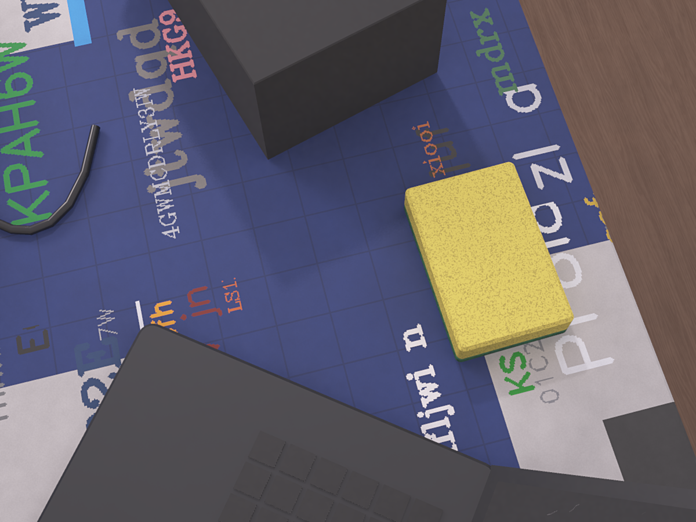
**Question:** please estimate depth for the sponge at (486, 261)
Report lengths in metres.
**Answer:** 0.576

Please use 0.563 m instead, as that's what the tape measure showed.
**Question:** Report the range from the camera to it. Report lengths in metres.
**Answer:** 0.563

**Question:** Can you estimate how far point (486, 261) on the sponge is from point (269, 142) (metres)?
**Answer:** 0.152

